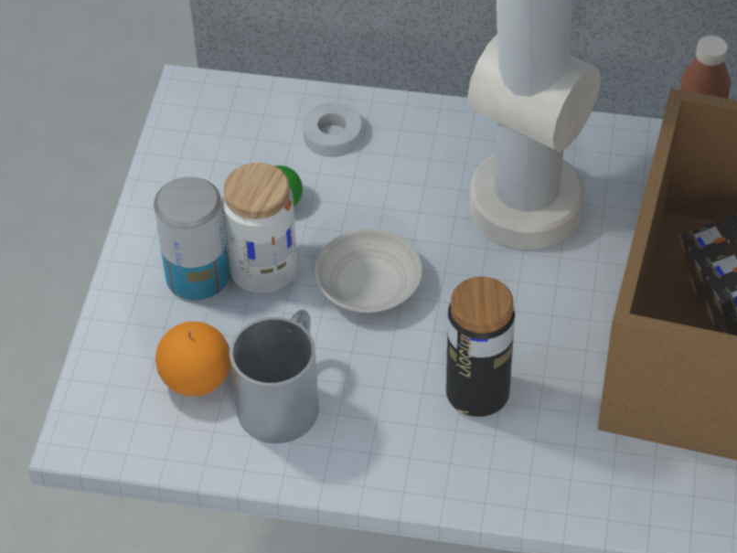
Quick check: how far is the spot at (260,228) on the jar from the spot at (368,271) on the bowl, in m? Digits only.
0.15
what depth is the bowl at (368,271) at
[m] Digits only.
1.92
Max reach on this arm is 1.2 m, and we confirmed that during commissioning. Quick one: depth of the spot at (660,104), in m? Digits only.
2.25
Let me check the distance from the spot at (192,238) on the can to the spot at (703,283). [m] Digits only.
0.5
